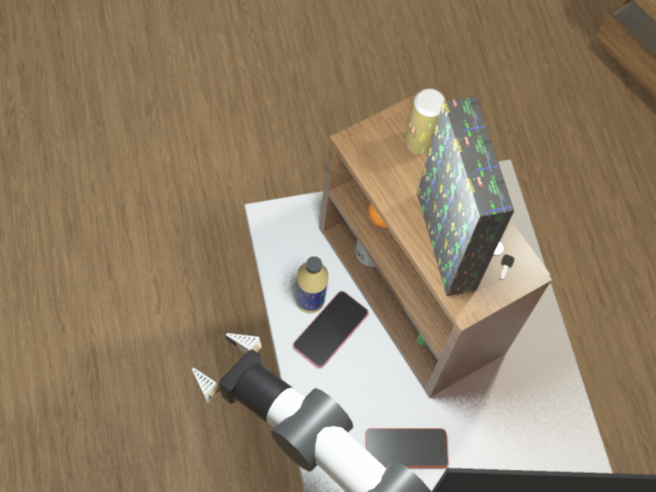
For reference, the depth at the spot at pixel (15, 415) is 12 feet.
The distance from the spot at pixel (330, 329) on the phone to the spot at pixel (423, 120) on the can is 2.2 feet.
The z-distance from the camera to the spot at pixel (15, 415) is 12 feet.
